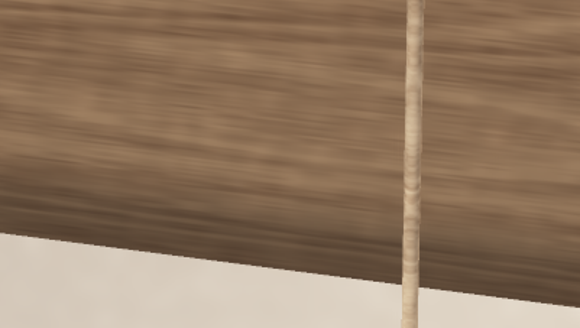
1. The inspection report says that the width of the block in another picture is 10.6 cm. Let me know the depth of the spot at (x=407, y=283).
~120.8 cm
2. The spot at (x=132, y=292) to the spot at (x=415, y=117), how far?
~41.9 cm
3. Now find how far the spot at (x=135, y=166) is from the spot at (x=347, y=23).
~18.4 cm
